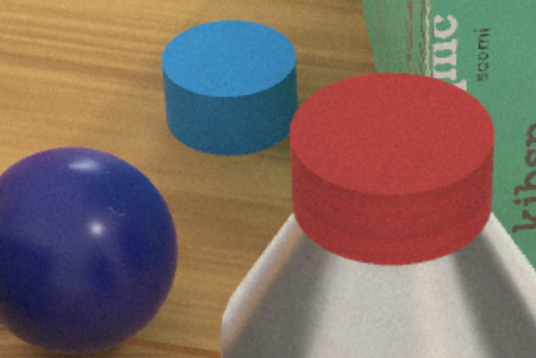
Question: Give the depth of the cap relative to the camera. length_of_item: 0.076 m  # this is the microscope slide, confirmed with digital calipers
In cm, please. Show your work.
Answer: Physical size ≈ 3.0 cm
Edge pixels: (164, 90), (296, 85)
Size in pixels = √((296 - 164)² + (90 - 85)²) = 132 px
Focal length ≈ 2300 px
Distance from the camera = focal length · physical size / size in pixels = 2300 · 3.0 / 132 = 52.3 cm
